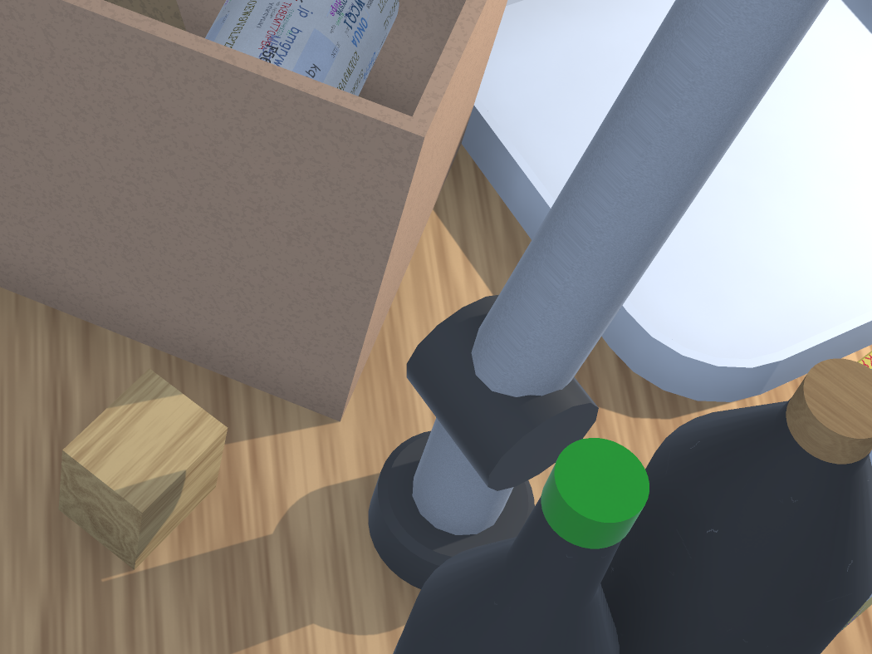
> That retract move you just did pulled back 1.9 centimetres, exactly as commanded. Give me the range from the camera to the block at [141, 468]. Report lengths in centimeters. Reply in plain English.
About 84.1 centimeters from the camera.
